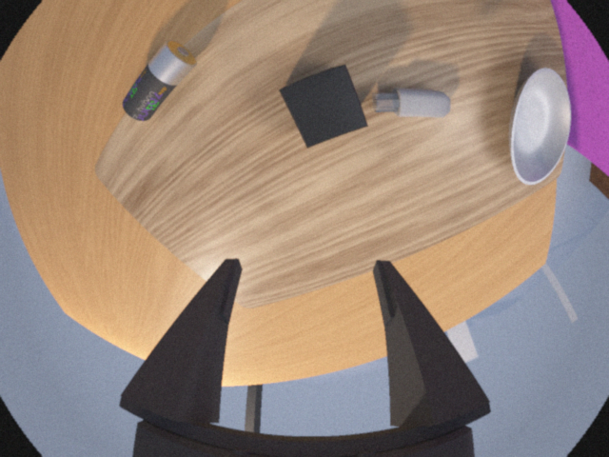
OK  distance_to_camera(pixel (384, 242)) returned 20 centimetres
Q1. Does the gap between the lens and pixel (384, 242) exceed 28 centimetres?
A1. nope

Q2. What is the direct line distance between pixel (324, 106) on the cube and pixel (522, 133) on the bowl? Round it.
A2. It comes to 19 centimetres.

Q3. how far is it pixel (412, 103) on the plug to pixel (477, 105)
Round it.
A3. 7 centimetres

